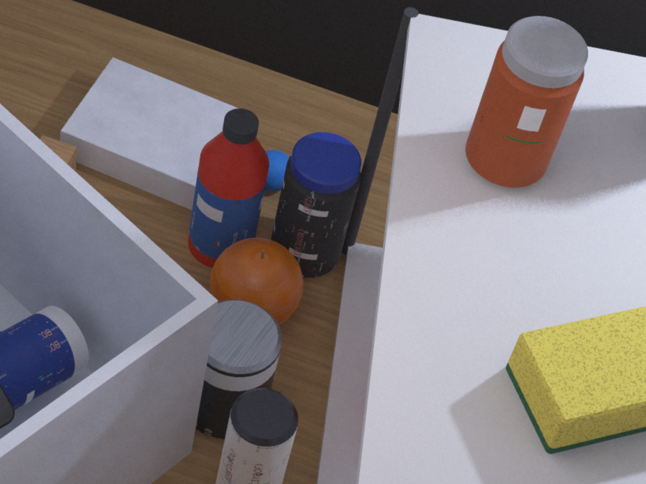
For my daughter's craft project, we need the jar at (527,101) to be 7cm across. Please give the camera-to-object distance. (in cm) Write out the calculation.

Physical span ≈ 6.1 cm
Edge pixels: (485, 87), (567, 115)
Span in the image = sqrt((567 - 485)^2 + (115 - 87)^2) = 87 px
Focal length ≈ 1640 px
Distance from the camera = focal length * physical span / span in the image = 1640 * 6.1 / 87 = 115.0 cm
